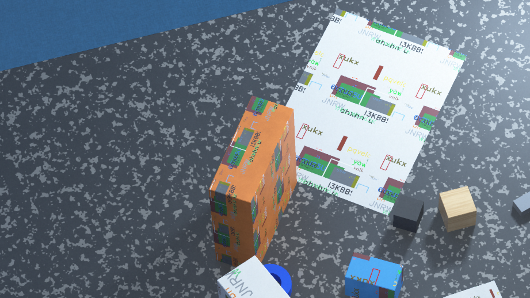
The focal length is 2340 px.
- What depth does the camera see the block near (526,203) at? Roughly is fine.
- 3.3 metres
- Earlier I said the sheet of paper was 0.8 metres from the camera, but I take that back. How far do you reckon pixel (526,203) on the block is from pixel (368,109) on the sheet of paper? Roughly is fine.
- 0.3 metres
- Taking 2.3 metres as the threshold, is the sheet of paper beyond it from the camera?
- Yes
